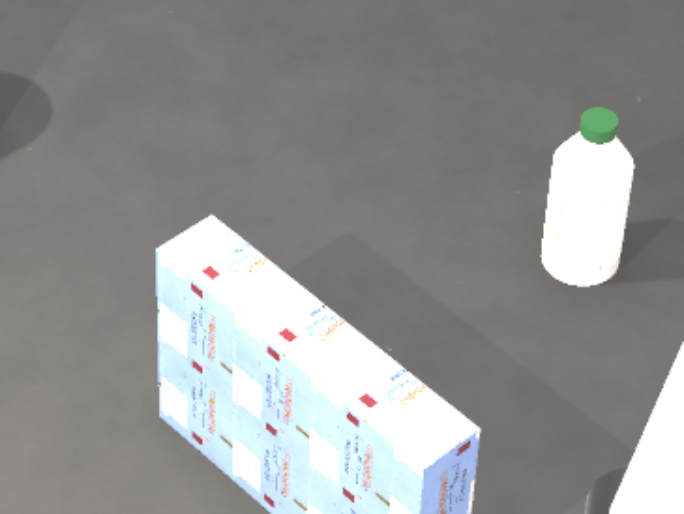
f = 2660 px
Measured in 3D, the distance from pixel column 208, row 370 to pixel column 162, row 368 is 0.07 m.
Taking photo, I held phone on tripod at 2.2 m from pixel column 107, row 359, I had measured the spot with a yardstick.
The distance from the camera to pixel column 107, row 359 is 2.2 m.
